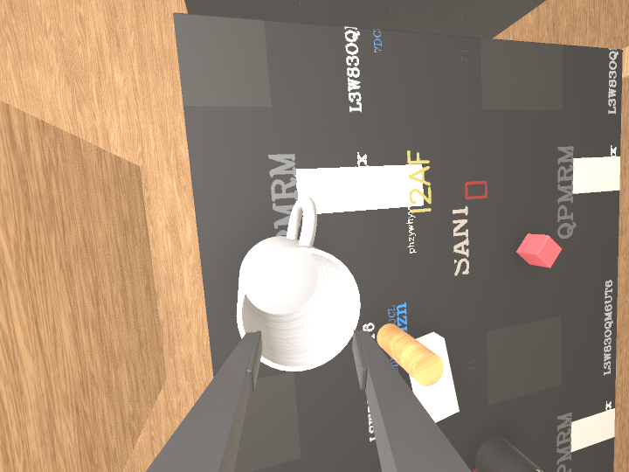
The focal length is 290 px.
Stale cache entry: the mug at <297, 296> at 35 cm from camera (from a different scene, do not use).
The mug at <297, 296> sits 28.7 cm from the camera.
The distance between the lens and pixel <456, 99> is 31.9 cm.
